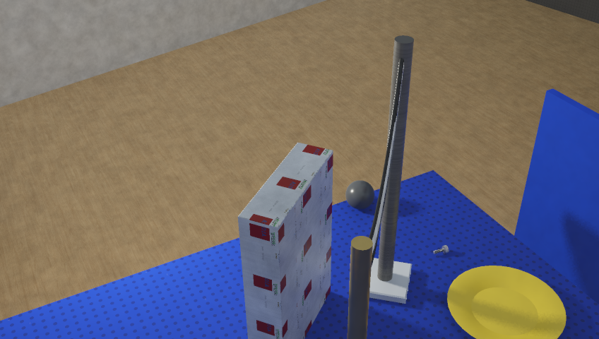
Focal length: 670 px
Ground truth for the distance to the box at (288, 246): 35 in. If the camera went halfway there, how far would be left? 17.5 in
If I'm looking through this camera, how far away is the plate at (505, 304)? ~43.5 in
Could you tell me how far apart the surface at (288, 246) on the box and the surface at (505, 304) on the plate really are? ~17 in
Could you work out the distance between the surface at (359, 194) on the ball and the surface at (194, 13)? ~120.4 in
